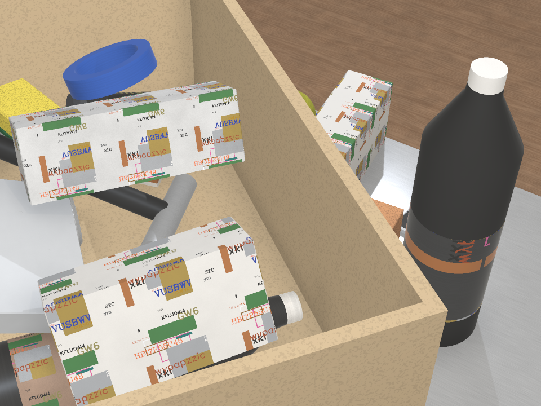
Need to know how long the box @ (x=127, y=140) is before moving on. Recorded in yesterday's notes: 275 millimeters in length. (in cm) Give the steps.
Actual span: about 27.5 cm (from the question)
No estimate is needed, so the answer is 27.5 cm.
